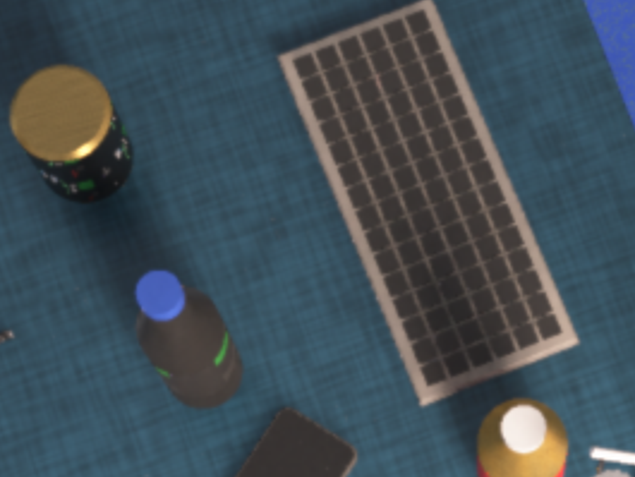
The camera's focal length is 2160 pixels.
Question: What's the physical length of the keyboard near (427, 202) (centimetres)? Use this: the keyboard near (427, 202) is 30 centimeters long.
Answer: 30

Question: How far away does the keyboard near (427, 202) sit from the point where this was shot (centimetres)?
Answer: 167

